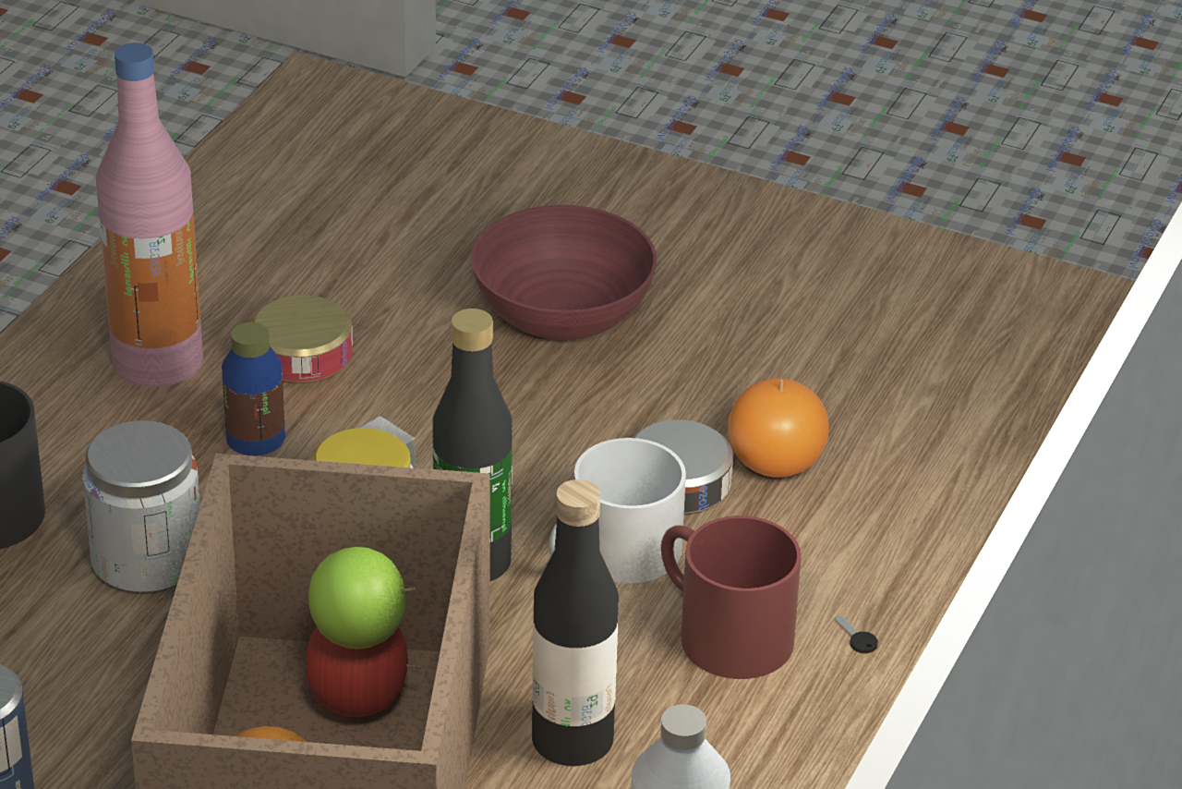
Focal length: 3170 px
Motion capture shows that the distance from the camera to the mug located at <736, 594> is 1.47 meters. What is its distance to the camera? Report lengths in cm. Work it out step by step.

Depth = 147.0 cm (given)
So the depth is 147.0 cm.
